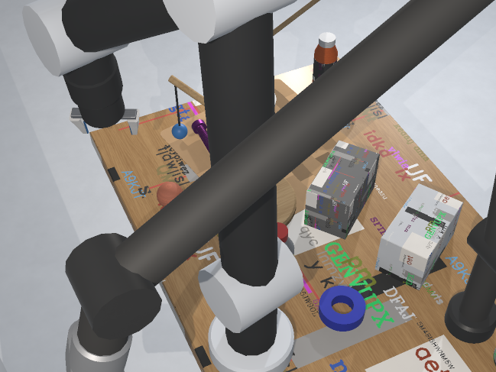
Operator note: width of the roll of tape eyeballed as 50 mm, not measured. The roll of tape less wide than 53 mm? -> No
